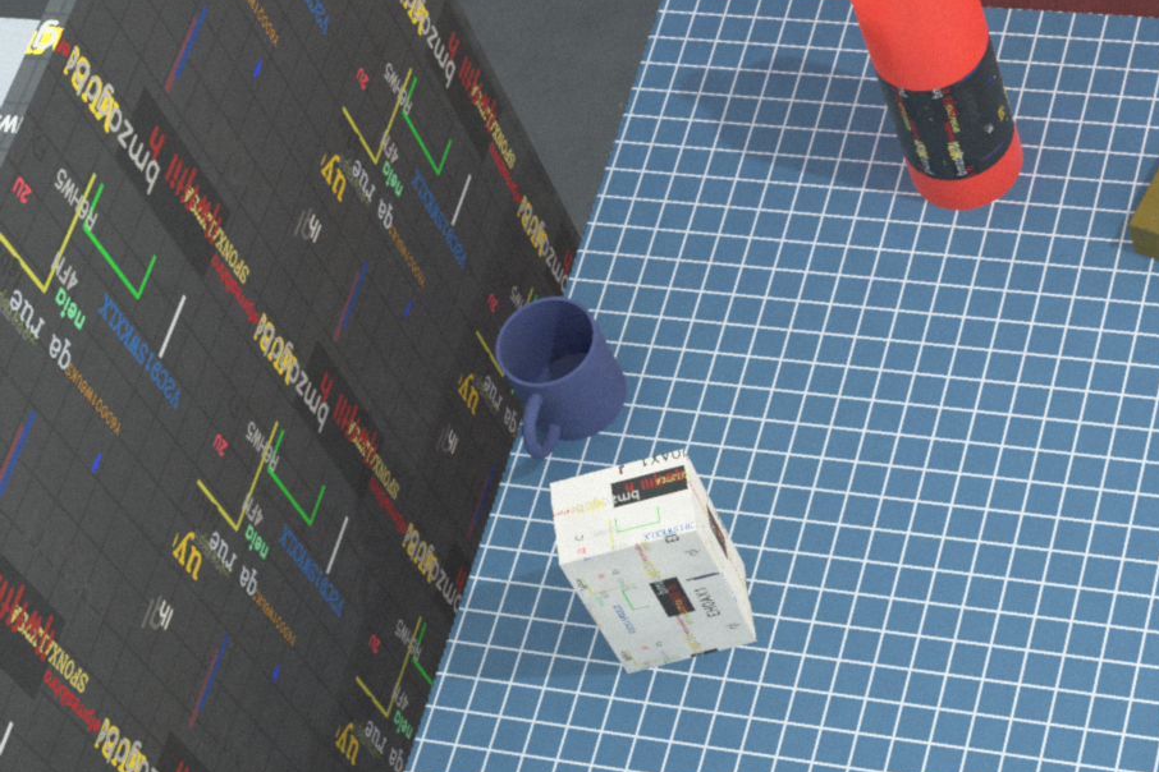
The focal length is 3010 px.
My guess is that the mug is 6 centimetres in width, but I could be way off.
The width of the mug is 8 centimetres.
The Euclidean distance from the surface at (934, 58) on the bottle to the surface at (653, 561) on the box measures 42 centimetres.
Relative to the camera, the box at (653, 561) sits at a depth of 202 centimetres.
